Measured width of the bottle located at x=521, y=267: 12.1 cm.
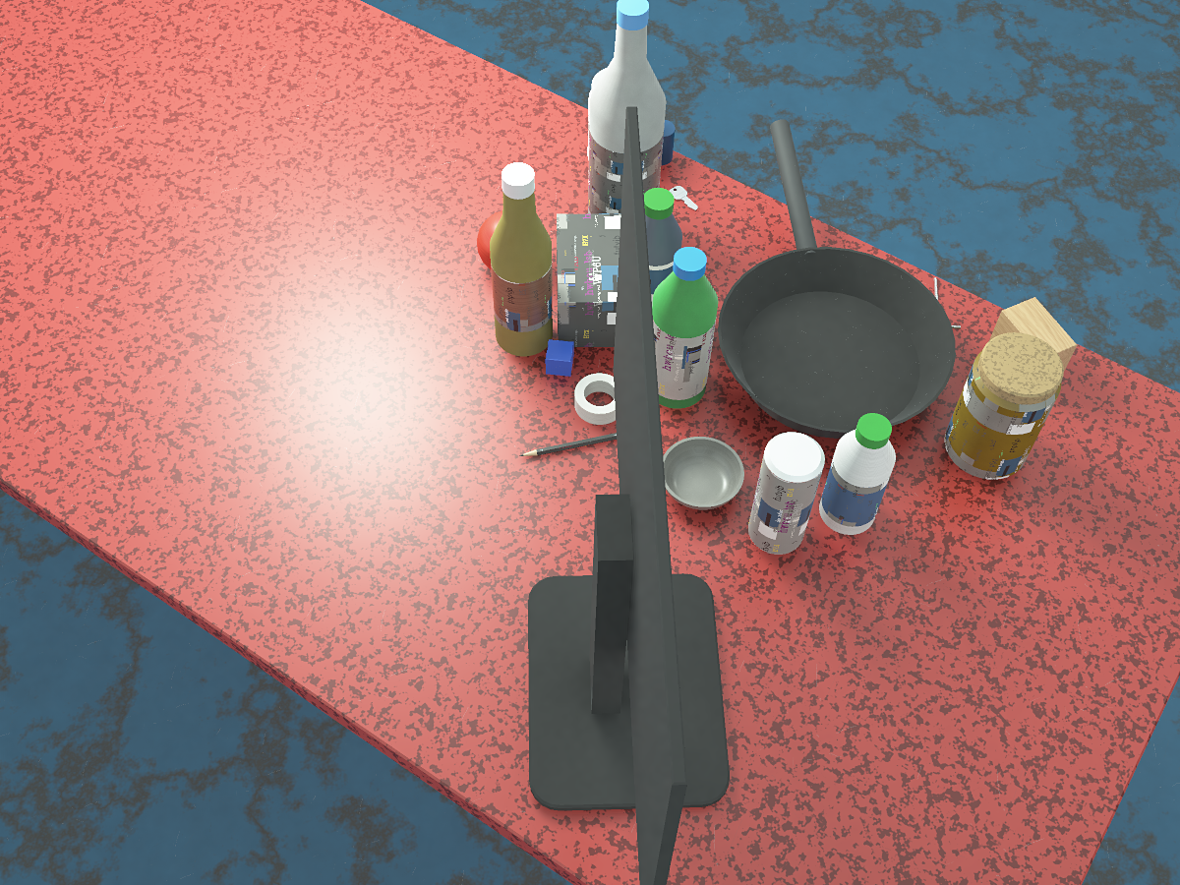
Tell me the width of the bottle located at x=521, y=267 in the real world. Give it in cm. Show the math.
Real span: about 12.1 cm (as stated)
There's nothing to calculate: the width is 12.1 cm.
